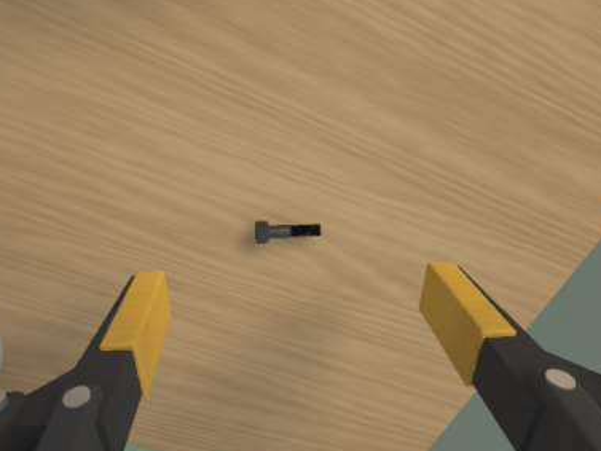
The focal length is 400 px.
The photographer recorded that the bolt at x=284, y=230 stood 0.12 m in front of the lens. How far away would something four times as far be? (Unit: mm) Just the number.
480

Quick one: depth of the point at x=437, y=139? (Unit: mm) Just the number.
121

